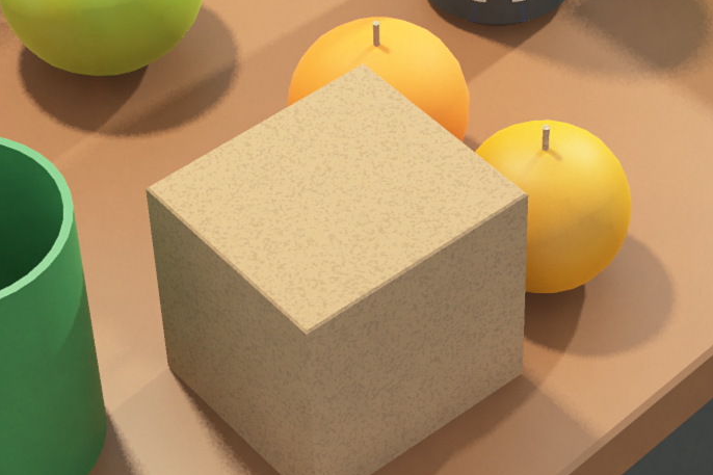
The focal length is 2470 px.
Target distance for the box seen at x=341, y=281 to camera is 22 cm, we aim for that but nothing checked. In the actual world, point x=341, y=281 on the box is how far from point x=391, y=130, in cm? It comes to 7cm.
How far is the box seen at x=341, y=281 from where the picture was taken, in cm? Approximately 77.1cm.
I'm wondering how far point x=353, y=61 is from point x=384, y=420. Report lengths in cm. Just about 14.2cm.
